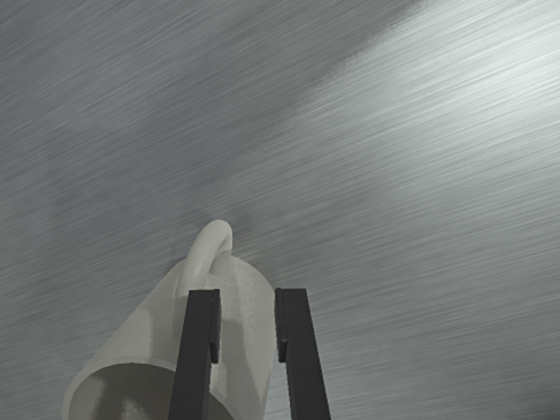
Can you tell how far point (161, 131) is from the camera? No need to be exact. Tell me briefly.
Estimated at 18 centimeters.
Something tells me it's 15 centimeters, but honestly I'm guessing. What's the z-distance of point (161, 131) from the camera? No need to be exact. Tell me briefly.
Close to 18 centimeters.
